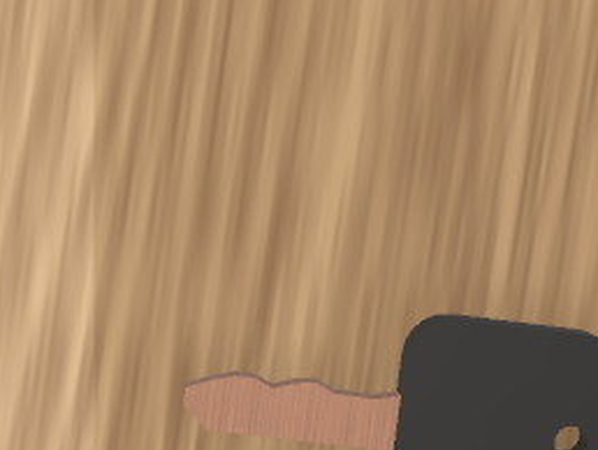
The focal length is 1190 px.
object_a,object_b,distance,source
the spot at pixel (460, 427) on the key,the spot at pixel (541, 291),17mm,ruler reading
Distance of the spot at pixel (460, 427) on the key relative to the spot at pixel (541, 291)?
17mm
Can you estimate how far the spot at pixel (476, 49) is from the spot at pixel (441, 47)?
Around 4mm
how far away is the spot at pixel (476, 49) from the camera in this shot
Around 126mm
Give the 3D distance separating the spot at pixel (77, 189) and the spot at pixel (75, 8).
Around 19mm
